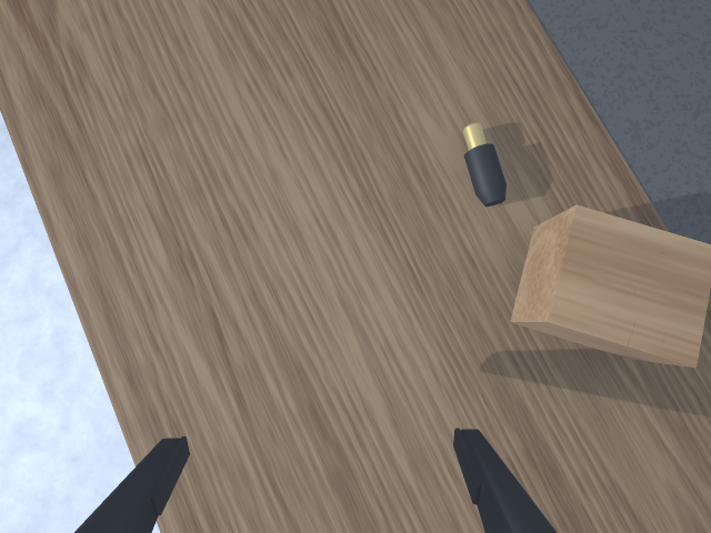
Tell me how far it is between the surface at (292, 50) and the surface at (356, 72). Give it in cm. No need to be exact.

4 centimeters

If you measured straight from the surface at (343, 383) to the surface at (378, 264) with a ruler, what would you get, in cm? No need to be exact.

6 centimeters

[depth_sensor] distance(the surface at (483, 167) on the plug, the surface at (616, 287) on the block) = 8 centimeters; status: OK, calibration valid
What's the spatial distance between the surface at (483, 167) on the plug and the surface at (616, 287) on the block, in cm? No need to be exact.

8 centimeters

